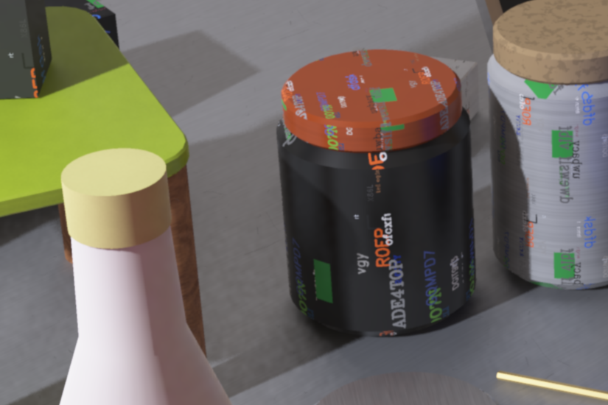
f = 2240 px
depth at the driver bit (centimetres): 96
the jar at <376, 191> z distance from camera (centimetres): 96
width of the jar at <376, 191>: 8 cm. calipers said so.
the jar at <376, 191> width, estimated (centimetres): 8
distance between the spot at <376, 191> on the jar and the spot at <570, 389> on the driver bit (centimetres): 11
